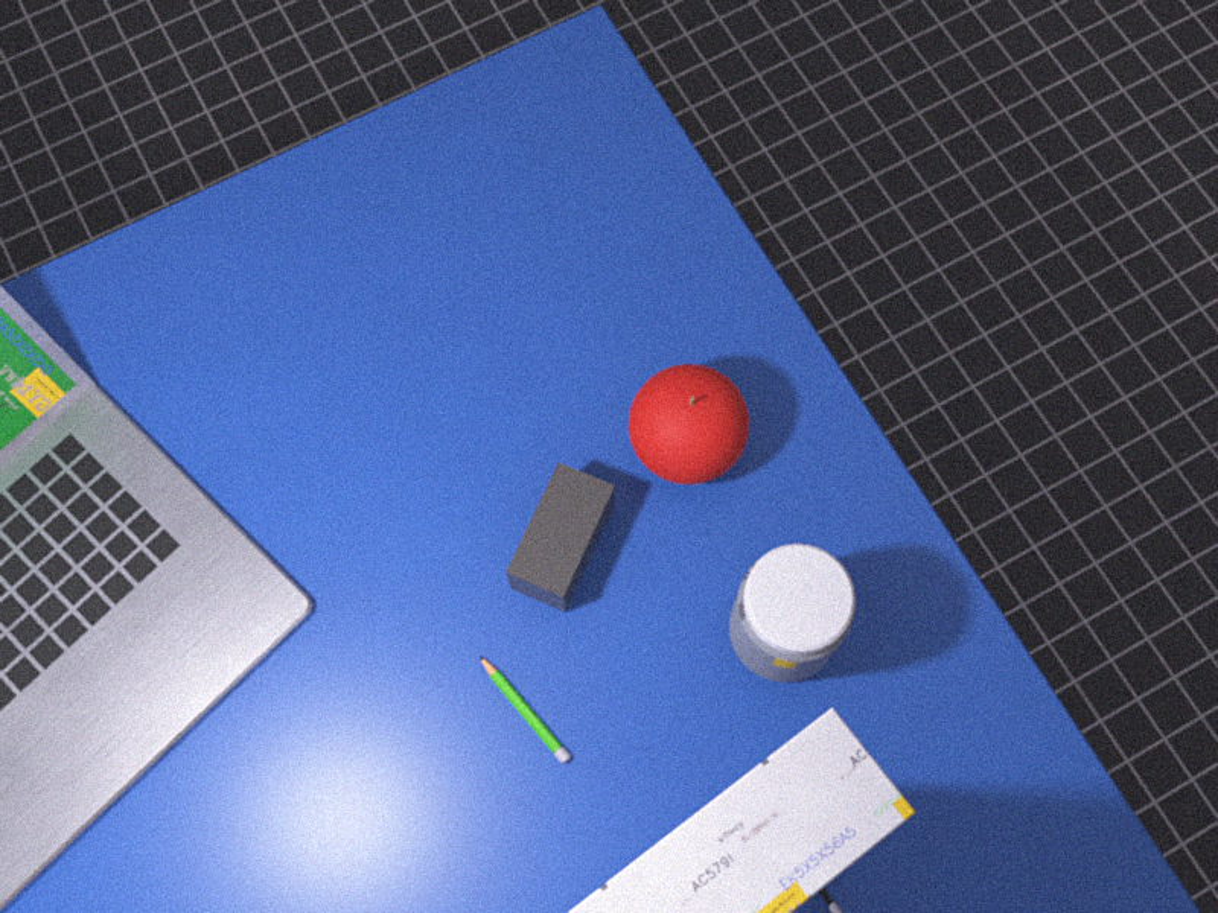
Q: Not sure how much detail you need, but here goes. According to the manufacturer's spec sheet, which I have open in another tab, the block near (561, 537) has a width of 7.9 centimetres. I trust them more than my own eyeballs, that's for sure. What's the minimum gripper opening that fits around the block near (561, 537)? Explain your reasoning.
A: Real span ≈ 7.9 cm (given)
There's nothing to calculate: the width is 7.9 cm.
